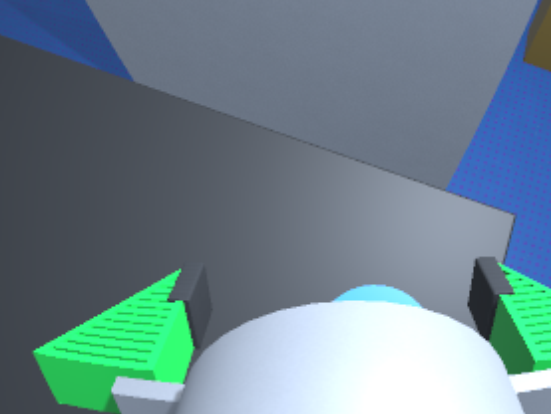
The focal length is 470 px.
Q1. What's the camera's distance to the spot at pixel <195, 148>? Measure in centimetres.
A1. It's about 32.5 centimetres away.

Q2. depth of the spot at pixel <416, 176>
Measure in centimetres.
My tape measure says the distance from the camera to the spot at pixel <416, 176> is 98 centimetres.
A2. 98 centimetres.

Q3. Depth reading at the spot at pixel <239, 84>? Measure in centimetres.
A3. That's 94.9 centimetres.

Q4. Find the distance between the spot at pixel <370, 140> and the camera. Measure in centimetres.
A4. That's 92.3 centimetres.

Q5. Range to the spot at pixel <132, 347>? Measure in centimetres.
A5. The camera is 10.5 centimetres from the spot at pixel <132, 347>.

